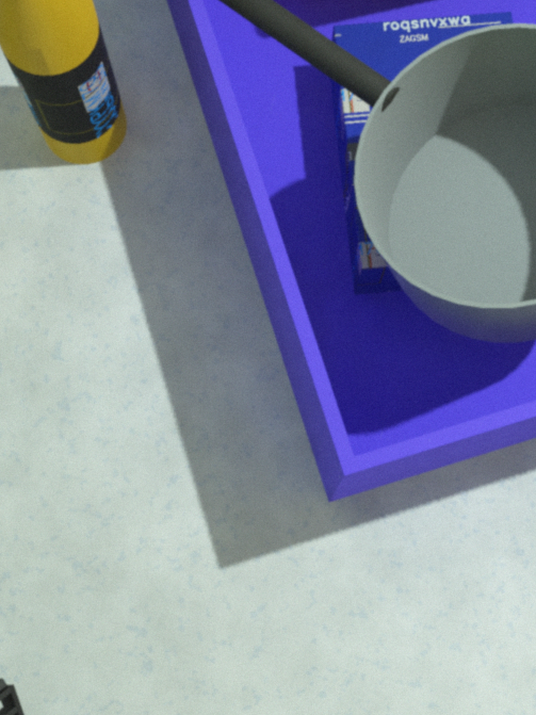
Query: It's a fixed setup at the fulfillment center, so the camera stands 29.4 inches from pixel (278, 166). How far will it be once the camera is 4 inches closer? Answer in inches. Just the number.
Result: 25.4
